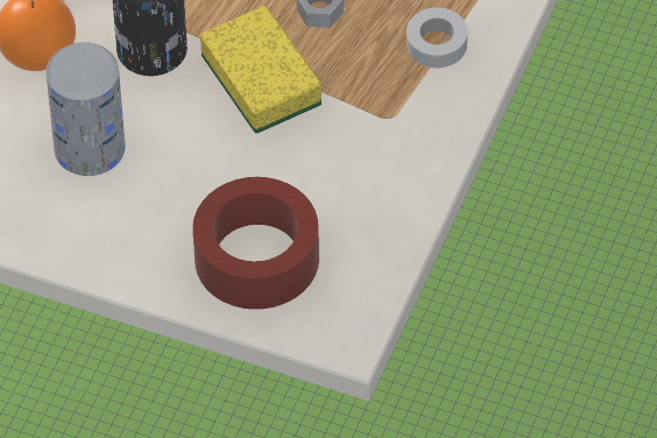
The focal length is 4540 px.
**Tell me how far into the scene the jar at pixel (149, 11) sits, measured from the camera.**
4.16 metres

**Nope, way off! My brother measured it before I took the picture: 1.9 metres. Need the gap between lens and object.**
1.9 metres

